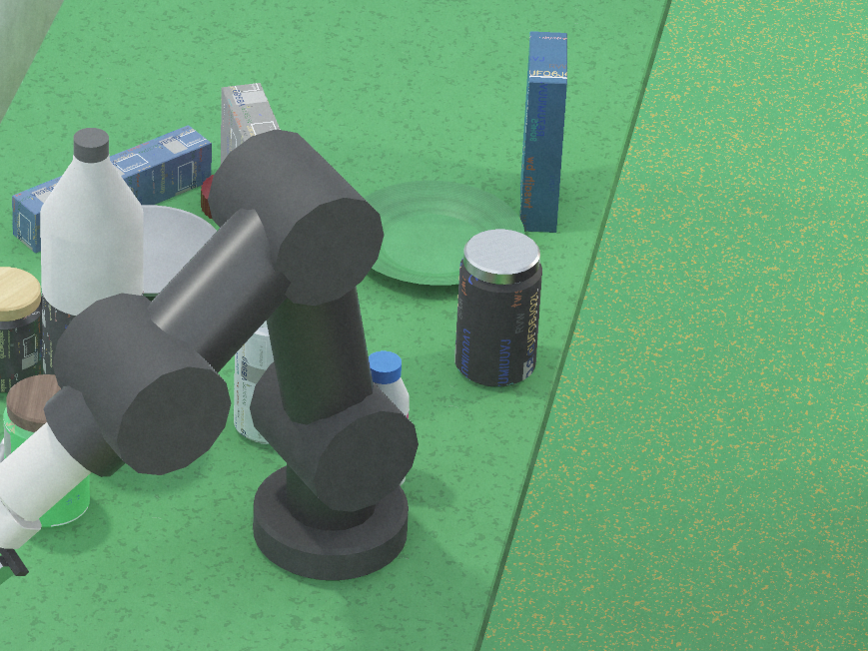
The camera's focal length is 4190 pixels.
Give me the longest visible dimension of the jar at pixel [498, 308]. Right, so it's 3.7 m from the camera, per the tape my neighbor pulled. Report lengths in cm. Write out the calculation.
Depth = 370.0 cm (from the question)
Edge pixels: (493, 386), (503, 230)
Size in the image = √((503 - 493)² + (386 - 230)²) = 156 px
True size = depth × size in the image / focal length = 370.0 × 156 / 4190 = 13.8 cm
